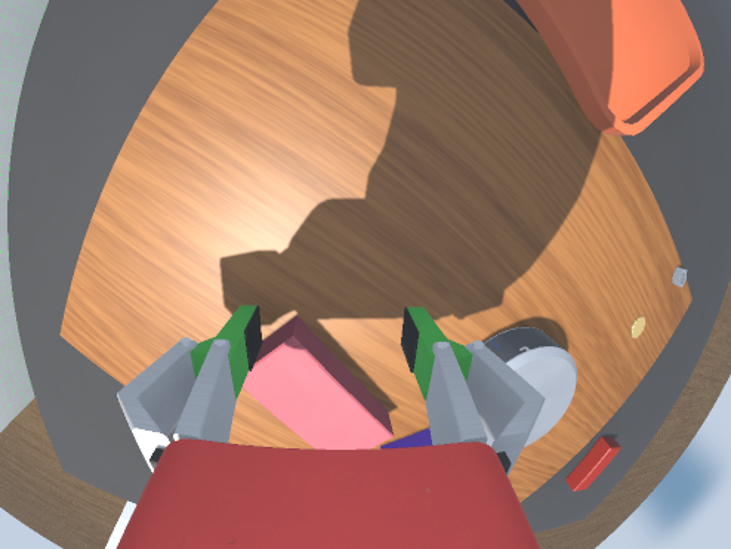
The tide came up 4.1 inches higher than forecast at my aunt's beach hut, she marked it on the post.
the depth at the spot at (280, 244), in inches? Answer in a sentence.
The spot at (280, 244) has a depth from the camera of 6.4 inches.
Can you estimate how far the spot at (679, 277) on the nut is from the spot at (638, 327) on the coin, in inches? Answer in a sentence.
Between the spot at (638, 327) on the coin and the spot at (679, 277) on the nut, the distance is 2.6 inches.
